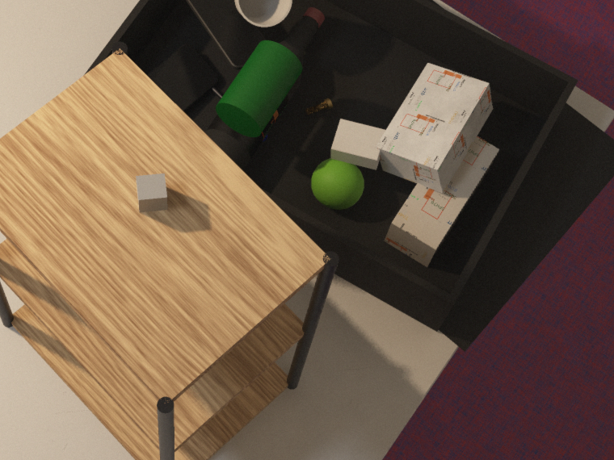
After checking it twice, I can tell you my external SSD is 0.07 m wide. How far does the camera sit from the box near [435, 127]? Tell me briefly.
About 1.8 m.

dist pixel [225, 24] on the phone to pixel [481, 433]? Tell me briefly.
Roughly 1.12 m in a straight line.

